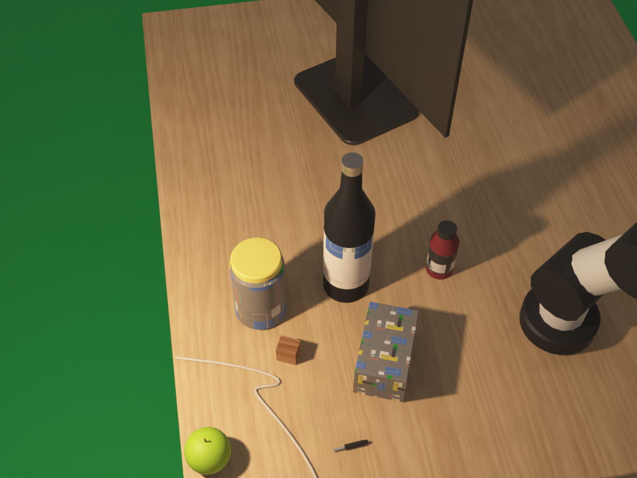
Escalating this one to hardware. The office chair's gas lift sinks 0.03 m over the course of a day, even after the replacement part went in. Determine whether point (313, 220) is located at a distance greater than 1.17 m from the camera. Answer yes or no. yes
